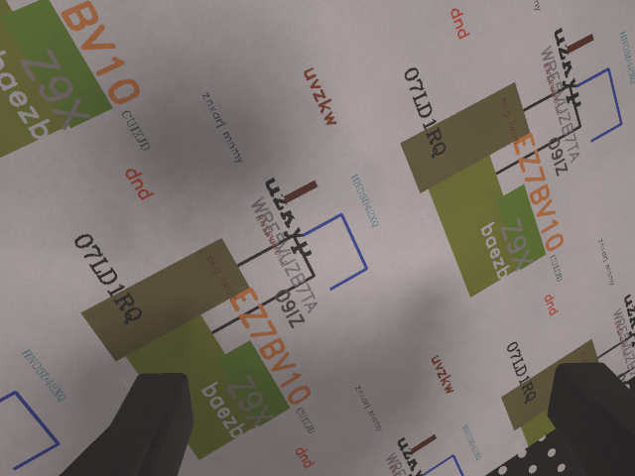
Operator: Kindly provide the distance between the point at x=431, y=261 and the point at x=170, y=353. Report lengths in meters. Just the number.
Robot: 0.085
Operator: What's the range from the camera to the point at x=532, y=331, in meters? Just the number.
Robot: 0.169
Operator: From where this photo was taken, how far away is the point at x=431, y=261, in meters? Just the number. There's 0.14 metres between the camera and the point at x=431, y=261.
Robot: 0.14
